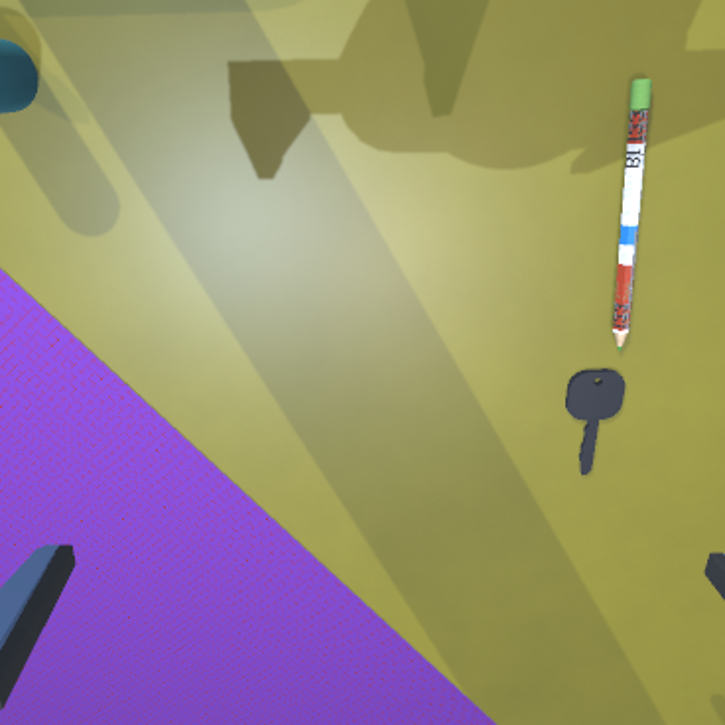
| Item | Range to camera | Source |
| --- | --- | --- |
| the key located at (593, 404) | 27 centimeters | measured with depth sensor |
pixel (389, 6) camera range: 20 centimeters
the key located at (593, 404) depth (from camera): 27 centimeters
